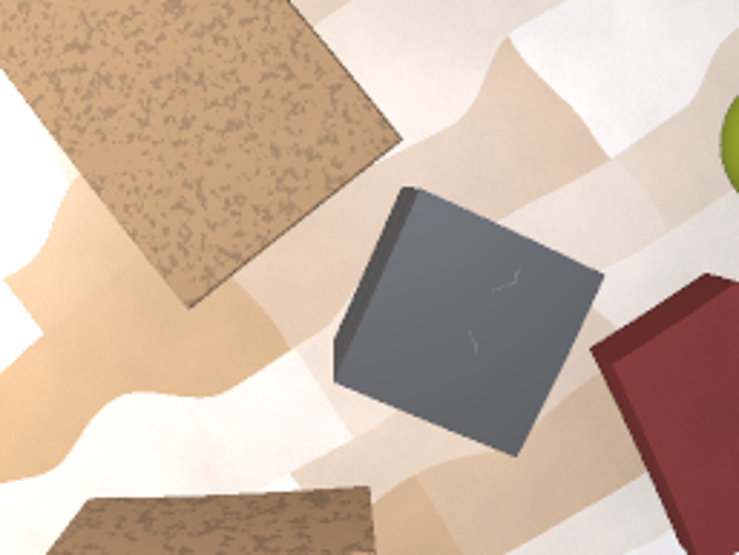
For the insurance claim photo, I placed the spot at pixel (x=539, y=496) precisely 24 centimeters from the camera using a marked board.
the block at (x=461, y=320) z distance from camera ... 17.9 centimeters
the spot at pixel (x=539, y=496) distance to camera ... 24 centimeters
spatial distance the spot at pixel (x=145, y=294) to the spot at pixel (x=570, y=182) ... 13.8 centimeters
